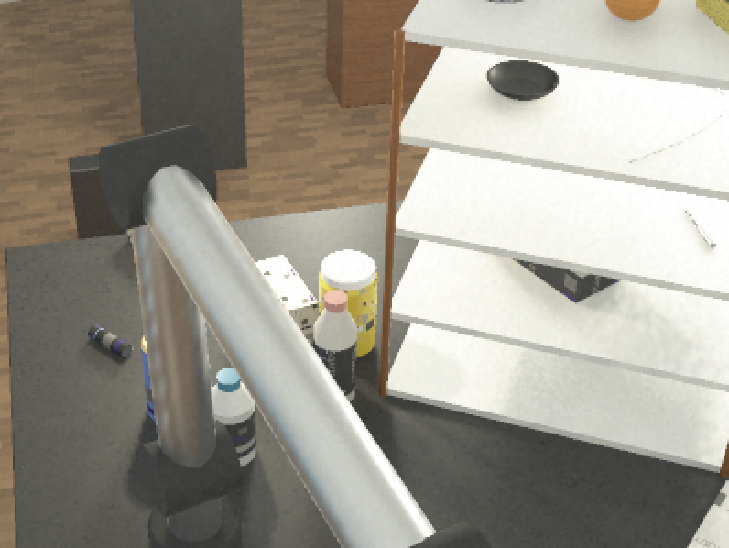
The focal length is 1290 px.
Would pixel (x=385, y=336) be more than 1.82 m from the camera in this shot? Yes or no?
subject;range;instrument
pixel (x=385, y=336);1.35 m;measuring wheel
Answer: No.
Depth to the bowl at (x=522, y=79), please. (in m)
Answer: 1.29 m from the camera.
